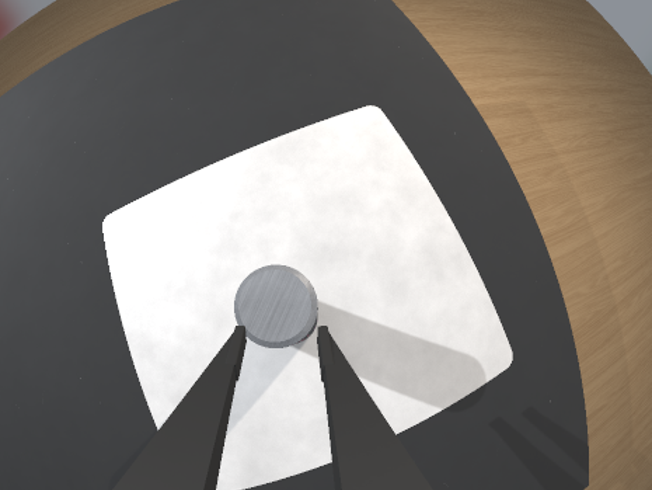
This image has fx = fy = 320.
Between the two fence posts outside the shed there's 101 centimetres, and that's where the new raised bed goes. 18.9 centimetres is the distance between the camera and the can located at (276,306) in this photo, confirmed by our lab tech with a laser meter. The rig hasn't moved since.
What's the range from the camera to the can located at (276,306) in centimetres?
18.9 centimetres
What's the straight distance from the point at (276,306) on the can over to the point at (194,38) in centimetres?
51.3 centimetres
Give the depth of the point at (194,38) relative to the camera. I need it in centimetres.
44.2 centimetres
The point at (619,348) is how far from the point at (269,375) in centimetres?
192.4 centimetres
